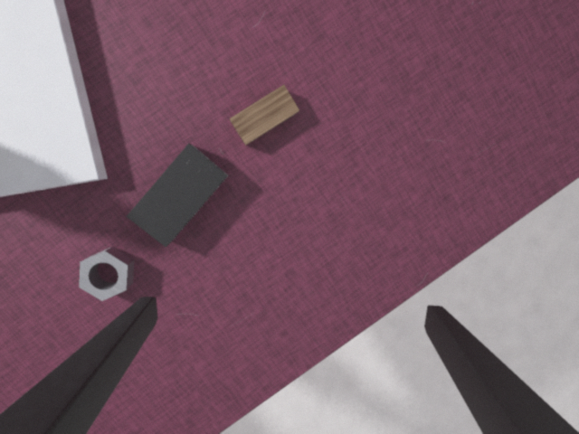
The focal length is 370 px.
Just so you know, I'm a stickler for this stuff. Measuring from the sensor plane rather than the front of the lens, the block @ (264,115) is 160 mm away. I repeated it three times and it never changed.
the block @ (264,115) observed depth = 160 mm
